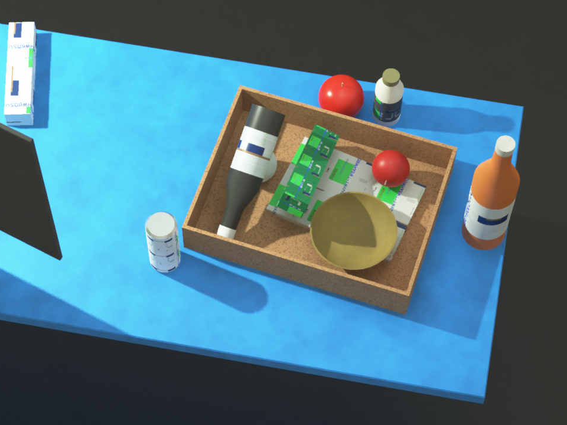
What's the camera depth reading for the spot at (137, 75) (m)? 2.98 m
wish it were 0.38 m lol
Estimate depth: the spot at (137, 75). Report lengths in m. 2.98 m
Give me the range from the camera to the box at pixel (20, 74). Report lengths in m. 2.93 m
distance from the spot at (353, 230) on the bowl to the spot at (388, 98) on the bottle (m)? 0.24 m
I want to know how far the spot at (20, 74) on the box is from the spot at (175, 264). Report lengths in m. 0.47 m
